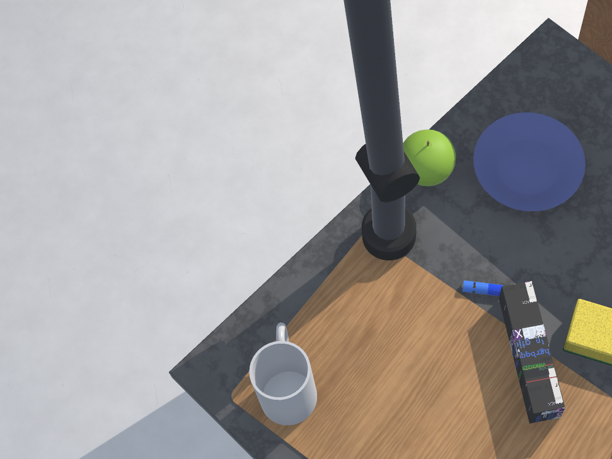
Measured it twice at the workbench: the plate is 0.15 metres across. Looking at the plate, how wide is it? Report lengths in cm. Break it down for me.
Physical size = 15.0 cm (as stated)
Answer: 15.0 cm
